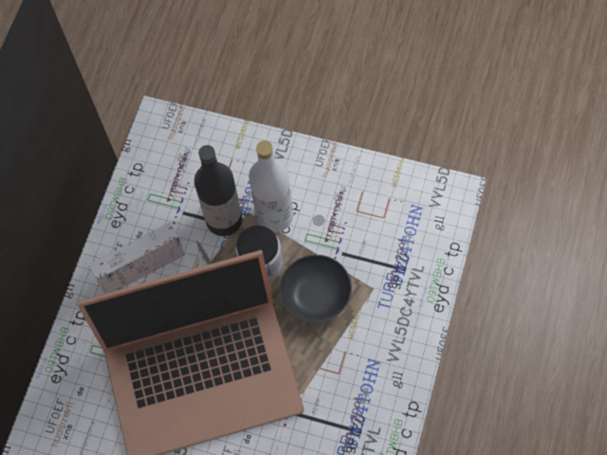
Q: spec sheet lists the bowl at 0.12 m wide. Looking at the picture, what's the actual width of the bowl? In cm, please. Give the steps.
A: Actual span = 12.0 cm (given)
Answer: 12.0 cm
